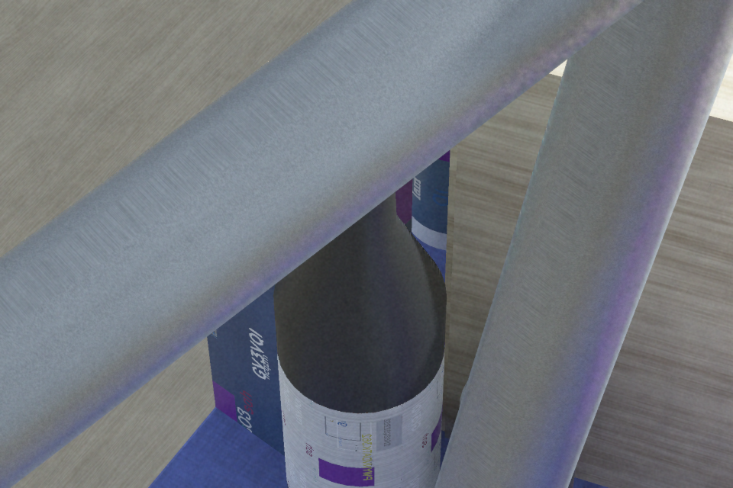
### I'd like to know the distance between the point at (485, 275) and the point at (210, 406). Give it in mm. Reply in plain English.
Estimated: 1150 millimetres.

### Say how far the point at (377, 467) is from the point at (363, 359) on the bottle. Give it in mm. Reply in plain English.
My estimate is 87 millimetres.

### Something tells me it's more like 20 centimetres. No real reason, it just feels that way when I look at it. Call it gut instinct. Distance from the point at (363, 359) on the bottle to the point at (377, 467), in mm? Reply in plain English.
Close to 87 millimetres.

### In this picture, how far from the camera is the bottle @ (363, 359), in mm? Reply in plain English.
Its depth is about 856 millimetres.

